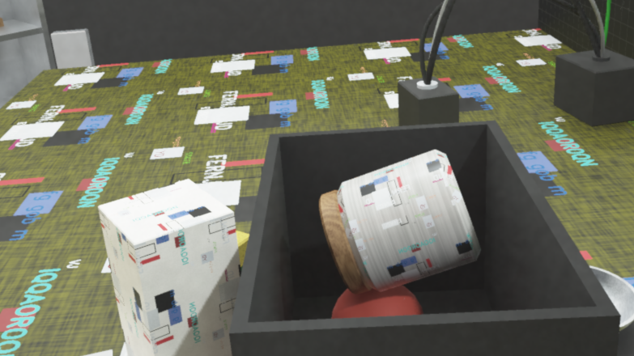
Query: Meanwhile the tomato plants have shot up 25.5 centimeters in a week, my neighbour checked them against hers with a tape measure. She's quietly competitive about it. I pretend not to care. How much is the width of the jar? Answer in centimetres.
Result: 10
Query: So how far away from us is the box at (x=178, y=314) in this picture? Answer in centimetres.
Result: 48.7
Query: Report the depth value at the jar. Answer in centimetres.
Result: 51.7
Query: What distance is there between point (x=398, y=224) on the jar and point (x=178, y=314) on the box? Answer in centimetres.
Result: 16.2
